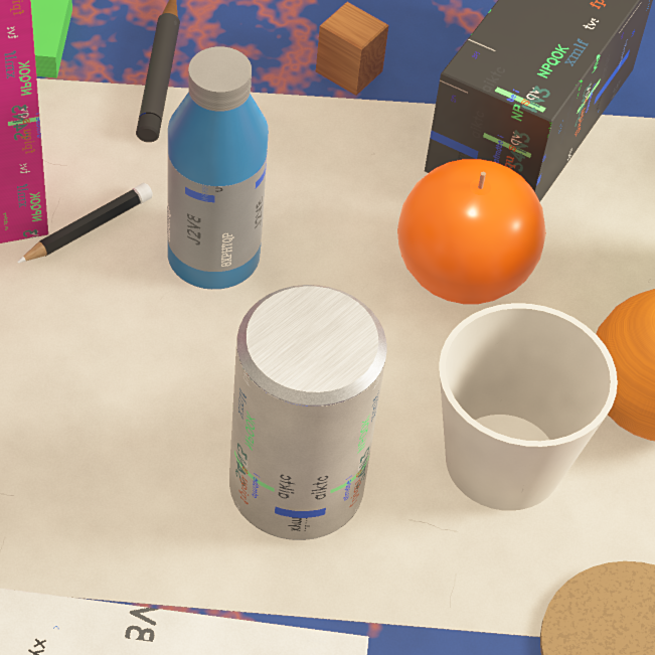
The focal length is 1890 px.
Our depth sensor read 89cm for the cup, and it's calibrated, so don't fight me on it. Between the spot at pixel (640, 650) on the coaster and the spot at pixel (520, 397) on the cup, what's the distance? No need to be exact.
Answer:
13cm
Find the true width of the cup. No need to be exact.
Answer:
7cm
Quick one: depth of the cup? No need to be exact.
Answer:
89cm
